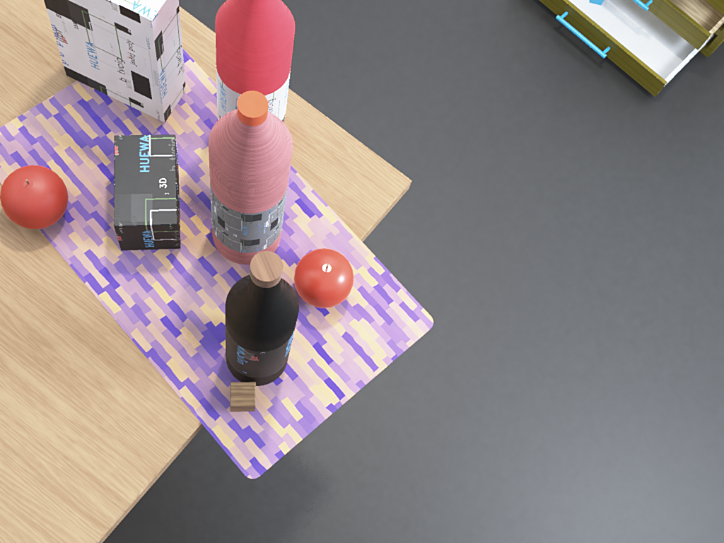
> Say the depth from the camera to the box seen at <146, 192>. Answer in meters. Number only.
1.056
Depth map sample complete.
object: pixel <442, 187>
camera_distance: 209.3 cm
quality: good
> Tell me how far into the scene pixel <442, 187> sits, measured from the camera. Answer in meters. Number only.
2.093
